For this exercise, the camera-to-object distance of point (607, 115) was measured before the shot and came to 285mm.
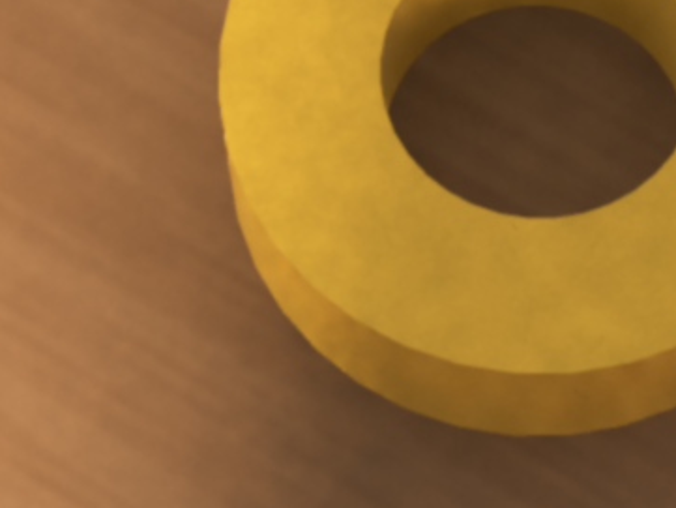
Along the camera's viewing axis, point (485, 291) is 265mm out.
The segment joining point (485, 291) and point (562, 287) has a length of 5mm.
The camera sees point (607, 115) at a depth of 285mm.
